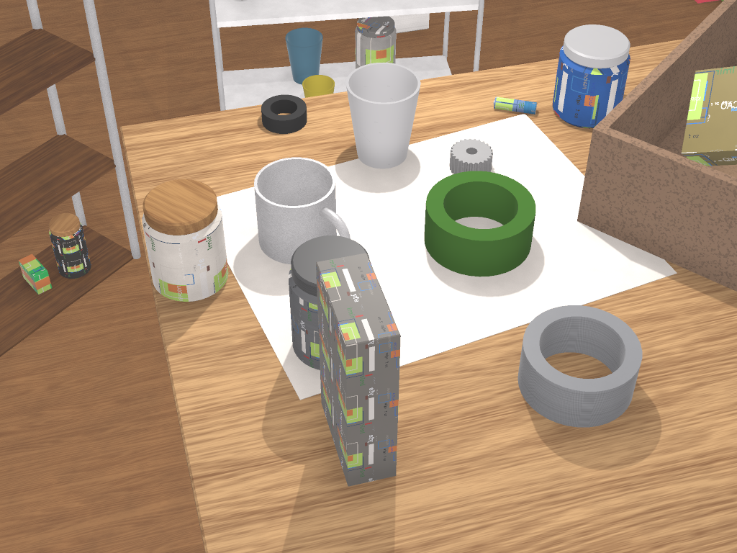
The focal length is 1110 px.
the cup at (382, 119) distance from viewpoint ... 119 cm
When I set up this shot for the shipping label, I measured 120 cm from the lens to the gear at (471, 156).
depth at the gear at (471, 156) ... 120 cm
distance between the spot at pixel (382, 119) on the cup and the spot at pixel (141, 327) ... 128 cm
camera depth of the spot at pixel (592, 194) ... 112 cm
